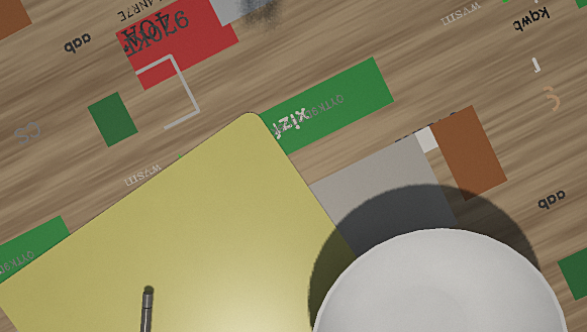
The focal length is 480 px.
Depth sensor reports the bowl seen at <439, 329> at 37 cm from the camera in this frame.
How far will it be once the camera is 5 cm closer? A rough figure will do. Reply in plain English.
That comes to 32 cm.
